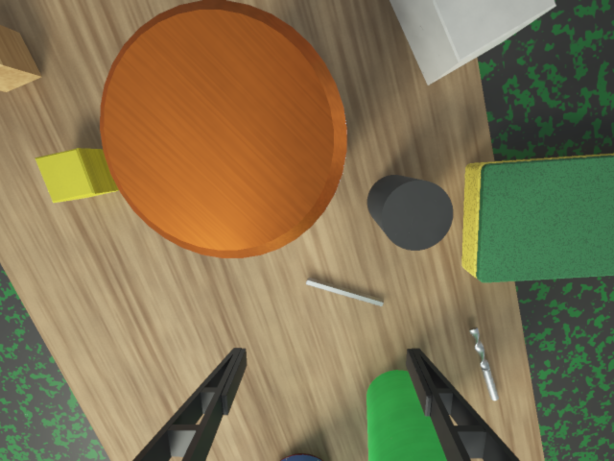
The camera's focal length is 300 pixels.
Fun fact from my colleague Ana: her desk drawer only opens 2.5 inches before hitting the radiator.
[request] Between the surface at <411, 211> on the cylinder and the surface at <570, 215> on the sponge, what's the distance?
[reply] 4 inches
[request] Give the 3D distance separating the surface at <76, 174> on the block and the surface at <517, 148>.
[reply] 10 inches
